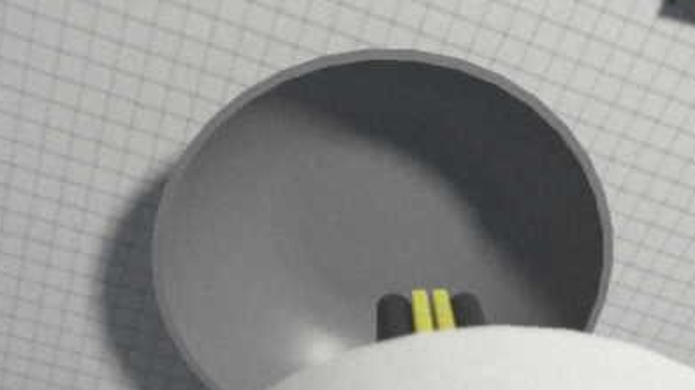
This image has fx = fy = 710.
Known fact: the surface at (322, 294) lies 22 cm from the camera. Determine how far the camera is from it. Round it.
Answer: 22 cm
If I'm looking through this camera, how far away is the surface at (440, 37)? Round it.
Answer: 19 cm
